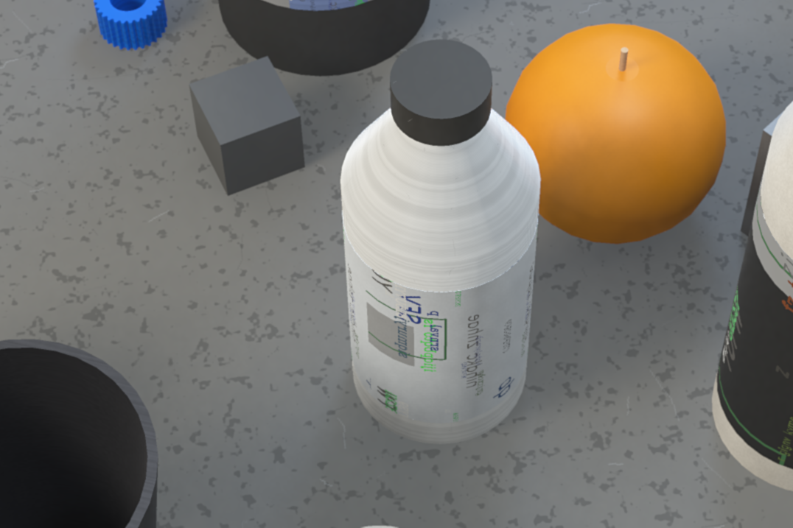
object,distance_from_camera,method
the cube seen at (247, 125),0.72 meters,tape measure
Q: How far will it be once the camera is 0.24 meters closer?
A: It works out to 0.48 meters.
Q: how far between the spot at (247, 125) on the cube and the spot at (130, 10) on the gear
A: Straight line: 0.106 meters.
